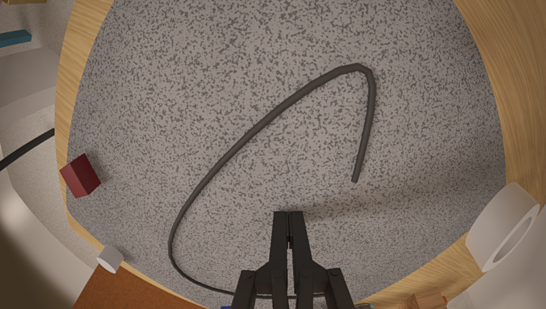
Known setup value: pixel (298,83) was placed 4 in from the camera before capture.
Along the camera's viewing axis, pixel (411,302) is 8.6 in out.
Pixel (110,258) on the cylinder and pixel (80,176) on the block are 5.2 in apart.
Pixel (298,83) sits 4 in from the camera.
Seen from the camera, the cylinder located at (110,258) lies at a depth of 7 in.
